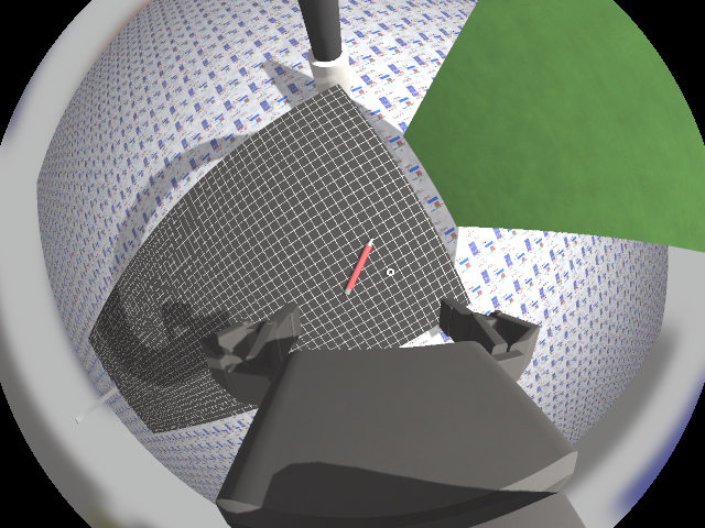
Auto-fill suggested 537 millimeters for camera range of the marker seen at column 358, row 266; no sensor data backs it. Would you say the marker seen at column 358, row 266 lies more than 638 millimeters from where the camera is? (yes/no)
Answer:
No.
